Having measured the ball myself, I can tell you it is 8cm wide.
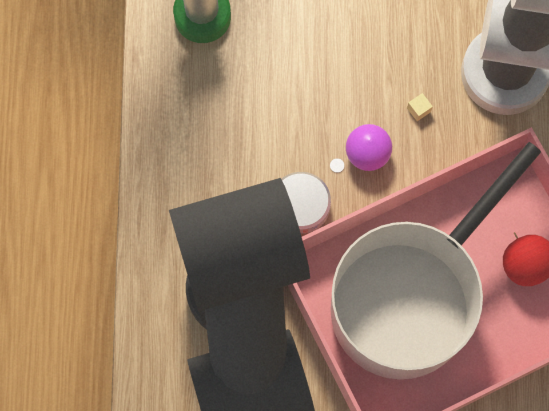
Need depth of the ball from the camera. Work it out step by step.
True span ≈ 8.0 cm (your figure)
Edge pixels: (352, 163), (385, 131)
Span in pixels = √((385 - 352)² + (163 - 131)²) = 46 px
Focal length ≈ 1340 px
Distance = focal length · true span / span in pixels = 1340 · 8.0 / 46 = 233.0 cm
